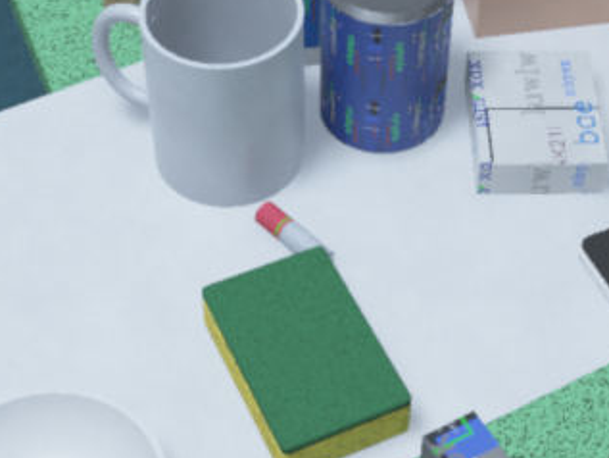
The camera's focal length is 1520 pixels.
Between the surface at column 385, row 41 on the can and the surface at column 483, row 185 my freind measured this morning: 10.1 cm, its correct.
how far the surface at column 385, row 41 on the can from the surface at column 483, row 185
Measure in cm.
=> 10.1 cm
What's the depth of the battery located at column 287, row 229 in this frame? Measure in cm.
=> 78.7 cm
